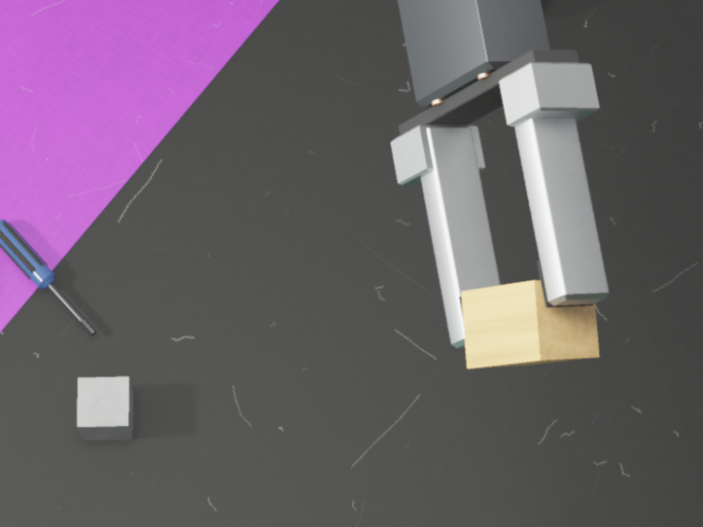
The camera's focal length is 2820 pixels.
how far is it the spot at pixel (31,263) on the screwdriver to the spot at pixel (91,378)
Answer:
80mm
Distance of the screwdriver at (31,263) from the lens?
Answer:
1537mm
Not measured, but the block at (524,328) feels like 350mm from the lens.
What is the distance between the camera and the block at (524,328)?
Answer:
1130mm
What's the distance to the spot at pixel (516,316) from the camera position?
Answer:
1134mm
